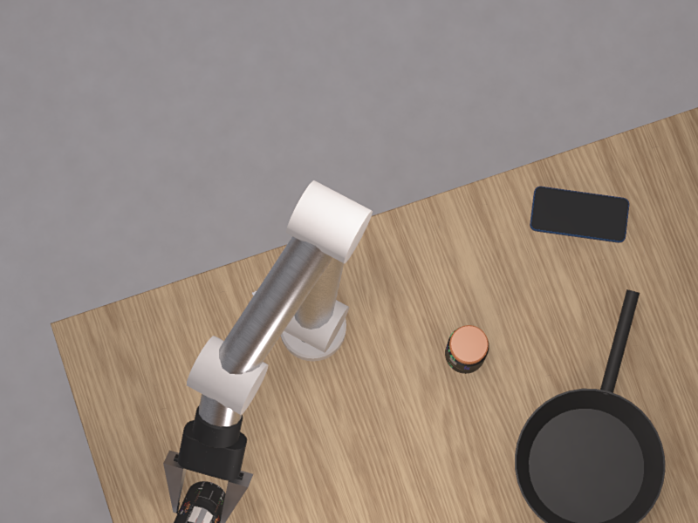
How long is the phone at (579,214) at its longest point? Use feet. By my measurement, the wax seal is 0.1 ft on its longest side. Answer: 0.5
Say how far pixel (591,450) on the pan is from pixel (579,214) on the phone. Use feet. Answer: 1.3
